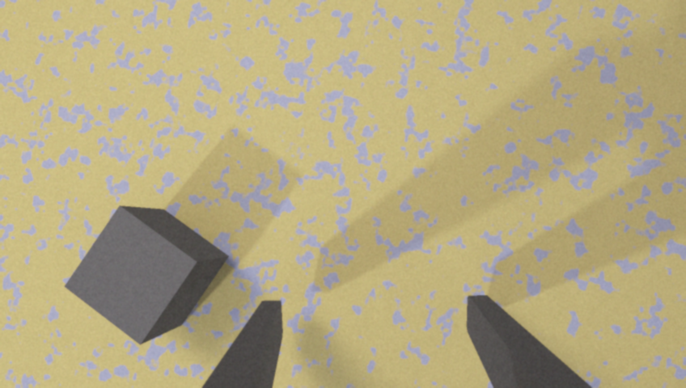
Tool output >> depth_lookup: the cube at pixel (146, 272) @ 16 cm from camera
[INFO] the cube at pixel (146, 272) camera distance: 16 cm
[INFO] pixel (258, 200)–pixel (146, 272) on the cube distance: 5 cm
